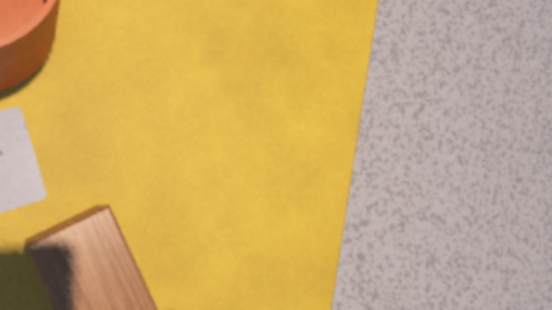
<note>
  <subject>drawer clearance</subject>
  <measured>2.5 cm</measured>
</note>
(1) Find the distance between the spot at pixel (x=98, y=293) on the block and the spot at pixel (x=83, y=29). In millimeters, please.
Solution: 155mm.
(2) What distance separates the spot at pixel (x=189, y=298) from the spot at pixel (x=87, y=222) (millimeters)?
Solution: 98mm.
